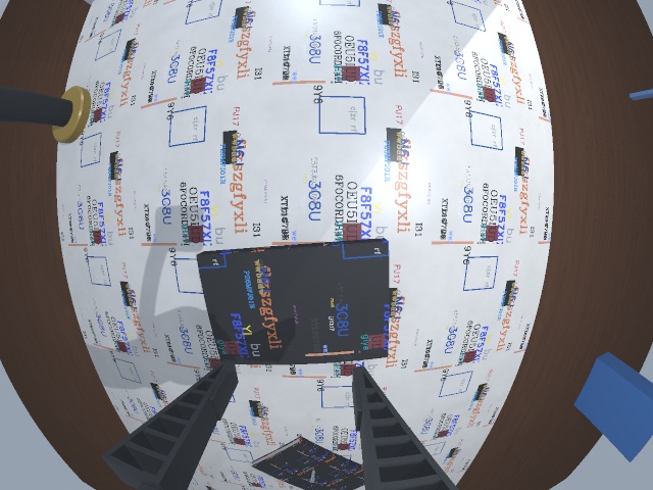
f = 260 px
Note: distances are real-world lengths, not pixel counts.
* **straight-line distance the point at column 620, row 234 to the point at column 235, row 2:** 231 cm
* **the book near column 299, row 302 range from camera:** 27 cm
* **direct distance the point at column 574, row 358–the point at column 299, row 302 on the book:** 217 cm
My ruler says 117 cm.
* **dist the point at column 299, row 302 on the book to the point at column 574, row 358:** 117 cm
